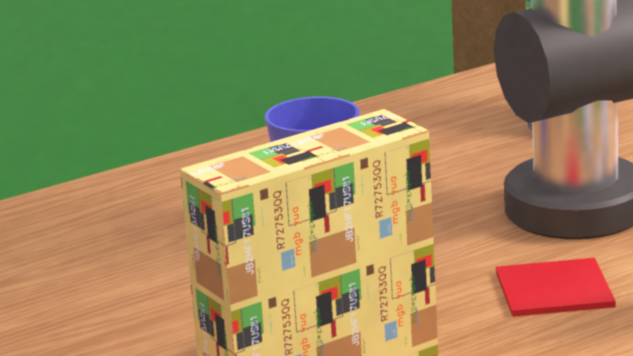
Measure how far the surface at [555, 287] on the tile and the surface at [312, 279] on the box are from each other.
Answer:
About 0.32 m.
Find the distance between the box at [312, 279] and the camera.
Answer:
Estimated at 1.6 m.
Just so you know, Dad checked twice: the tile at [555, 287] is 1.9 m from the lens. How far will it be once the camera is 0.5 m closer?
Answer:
That comes to 1.4 m.
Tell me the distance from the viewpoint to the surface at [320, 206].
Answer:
Depth: 1.63 m.
